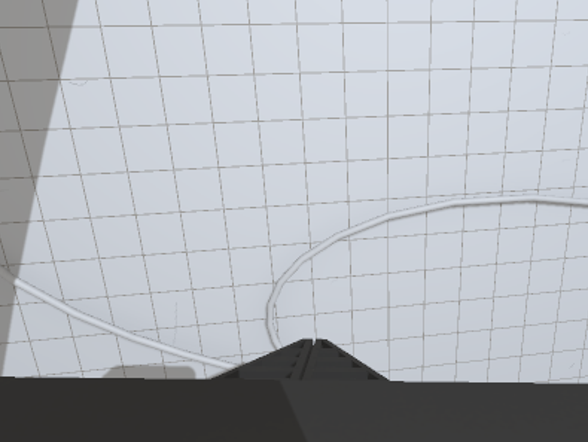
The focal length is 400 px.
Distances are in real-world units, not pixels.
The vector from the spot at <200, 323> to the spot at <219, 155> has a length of 7.9 centimetres.
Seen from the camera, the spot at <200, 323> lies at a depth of 19.3 centimetres.
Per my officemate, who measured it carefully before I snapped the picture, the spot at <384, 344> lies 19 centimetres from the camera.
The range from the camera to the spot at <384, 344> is 19 centimetres.
